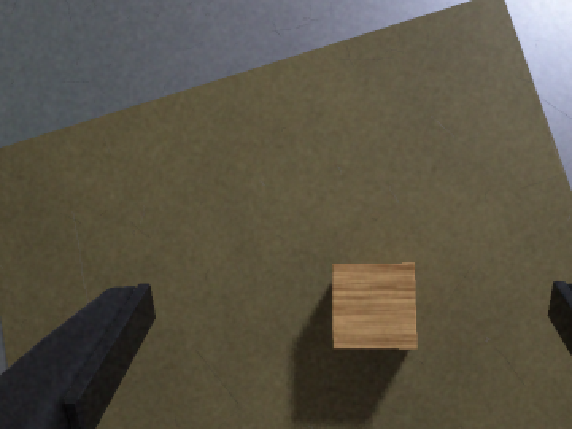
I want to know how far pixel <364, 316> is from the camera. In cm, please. 19.8
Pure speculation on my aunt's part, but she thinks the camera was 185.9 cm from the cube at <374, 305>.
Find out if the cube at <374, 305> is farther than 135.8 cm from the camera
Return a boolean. False
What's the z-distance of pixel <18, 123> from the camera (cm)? 27.9
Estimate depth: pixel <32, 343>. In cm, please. 26.1
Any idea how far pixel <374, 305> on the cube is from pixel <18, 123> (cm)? 20
